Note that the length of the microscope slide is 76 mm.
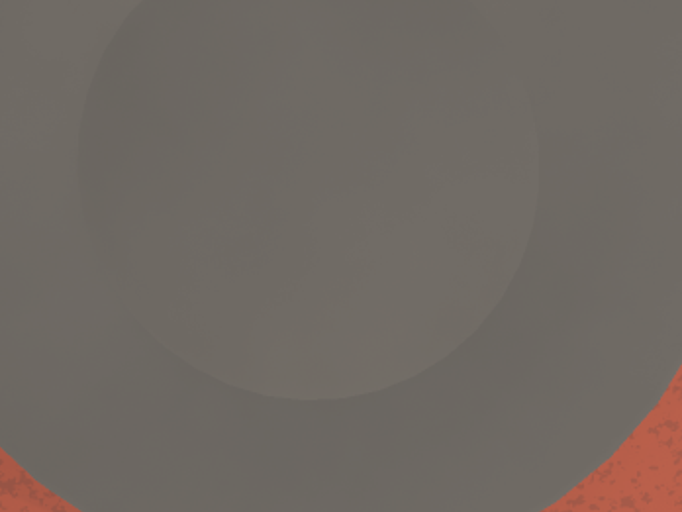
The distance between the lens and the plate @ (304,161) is 205 mm.
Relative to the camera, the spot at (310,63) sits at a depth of 200 mm.
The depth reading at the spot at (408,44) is 197 mm.
